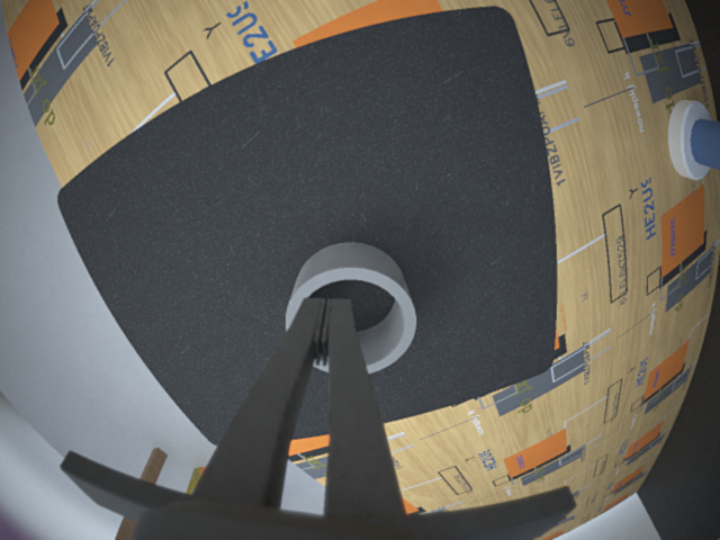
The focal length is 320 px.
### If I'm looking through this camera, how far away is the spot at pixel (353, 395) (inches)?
3

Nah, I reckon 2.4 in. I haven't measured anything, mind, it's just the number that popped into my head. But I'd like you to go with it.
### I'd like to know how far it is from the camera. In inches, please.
3

